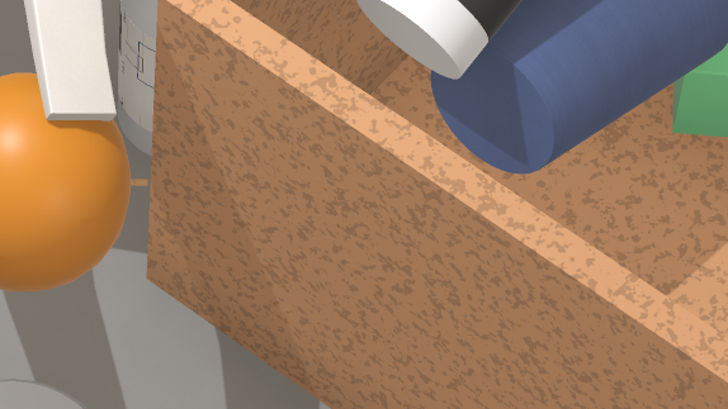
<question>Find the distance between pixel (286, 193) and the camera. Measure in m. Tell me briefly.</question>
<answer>It's roughly 1.47 m from the lens.</answer>
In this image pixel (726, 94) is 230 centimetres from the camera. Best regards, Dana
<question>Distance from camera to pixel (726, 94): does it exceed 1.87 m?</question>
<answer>Yes.</answer>
